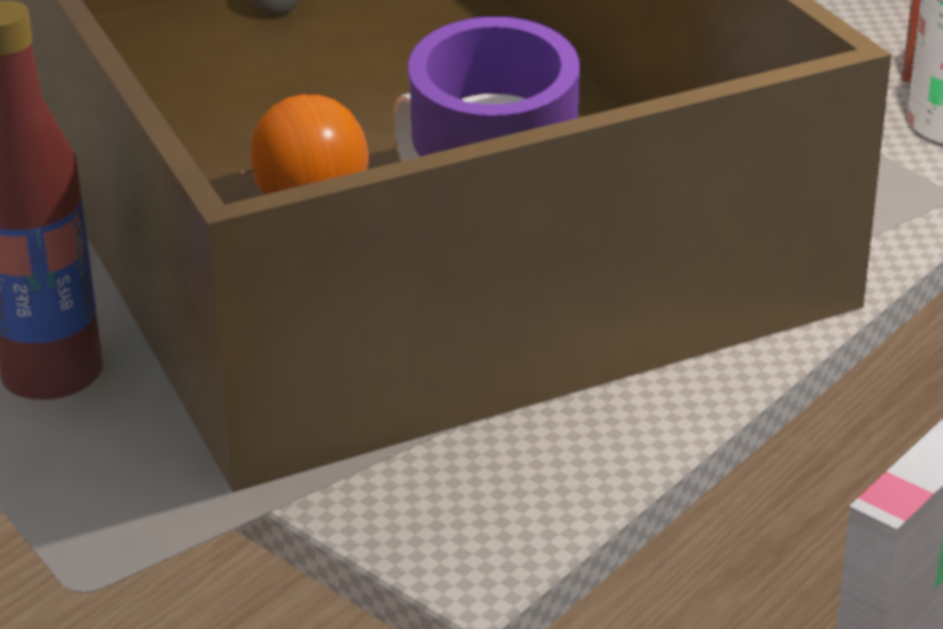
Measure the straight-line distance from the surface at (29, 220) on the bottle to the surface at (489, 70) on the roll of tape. 11.1 in
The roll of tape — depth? 46.4 in
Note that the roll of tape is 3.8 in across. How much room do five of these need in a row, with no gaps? 19 in
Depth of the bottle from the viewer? 42.8 in
